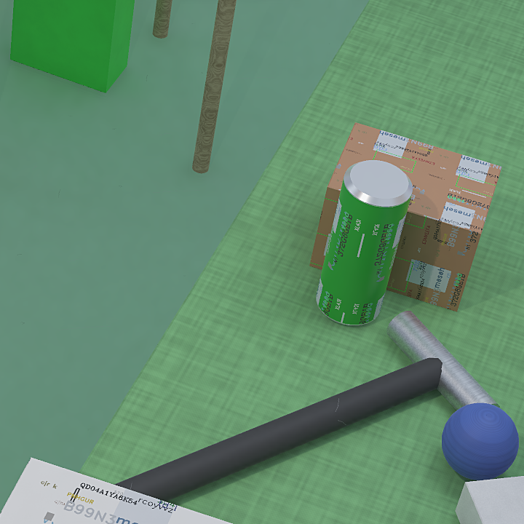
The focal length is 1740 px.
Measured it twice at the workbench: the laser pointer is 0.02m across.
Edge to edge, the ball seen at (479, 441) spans 0.06m.
